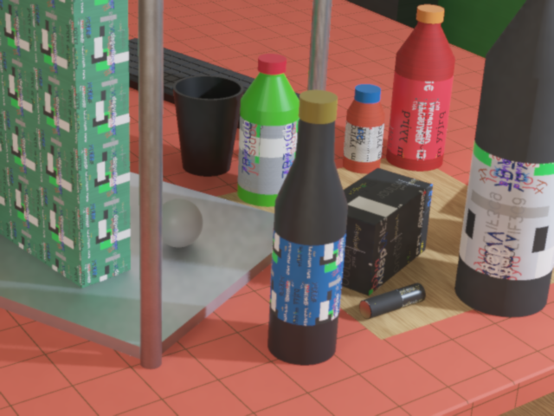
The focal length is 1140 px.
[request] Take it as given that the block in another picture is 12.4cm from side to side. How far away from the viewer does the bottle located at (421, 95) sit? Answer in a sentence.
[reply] The distance between the lens and the bottle located at (421, 95) is 130.1cm.
